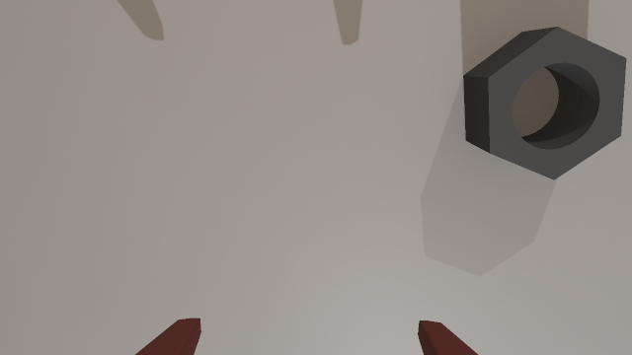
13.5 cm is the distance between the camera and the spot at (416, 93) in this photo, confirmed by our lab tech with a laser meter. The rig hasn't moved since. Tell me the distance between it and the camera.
13.5 cm
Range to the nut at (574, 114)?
12.7 cm
